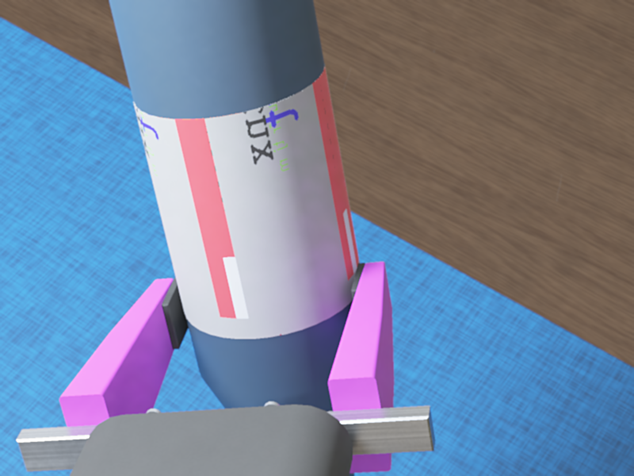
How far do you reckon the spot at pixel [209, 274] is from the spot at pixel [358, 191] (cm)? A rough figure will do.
132 cm
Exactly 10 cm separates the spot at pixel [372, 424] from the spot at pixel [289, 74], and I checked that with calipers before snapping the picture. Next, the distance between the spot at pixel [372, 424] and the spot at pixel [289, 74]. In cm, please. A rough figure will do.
10 cm
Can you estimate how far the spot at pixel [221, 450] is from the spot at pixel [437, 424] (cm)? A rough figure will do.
29 cm
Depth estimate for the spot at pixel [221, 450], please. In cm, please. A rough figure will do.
35 cm
